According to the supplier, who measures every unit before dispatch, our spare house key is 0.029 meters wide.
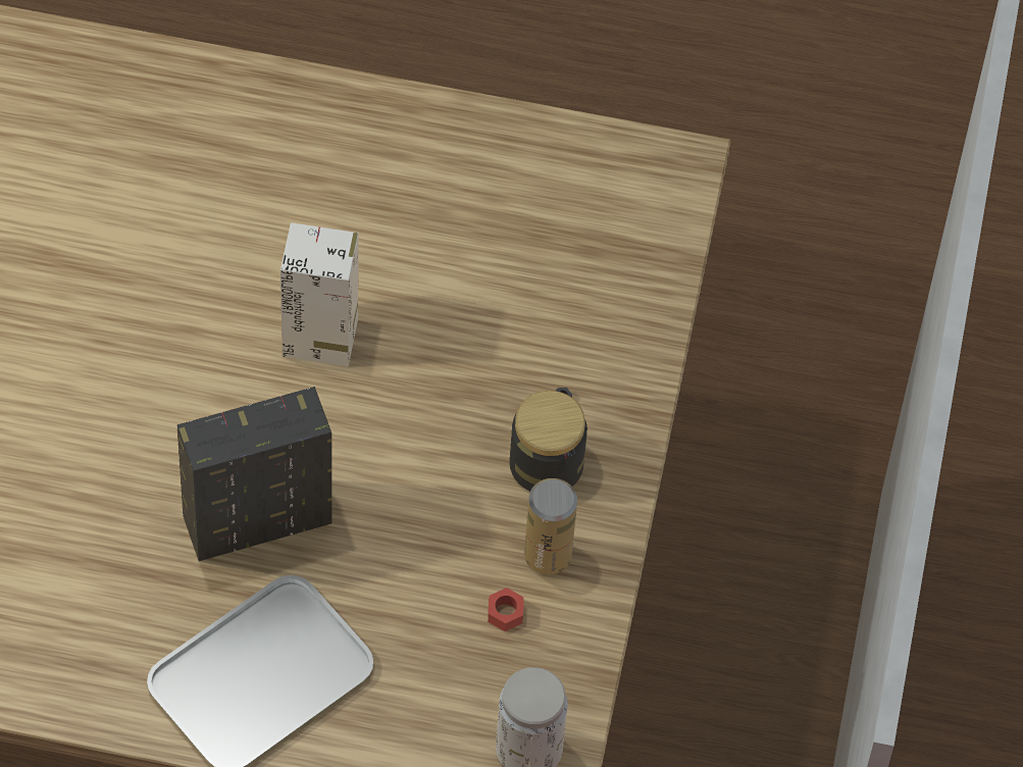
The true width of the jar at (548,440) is 0.08 meters.
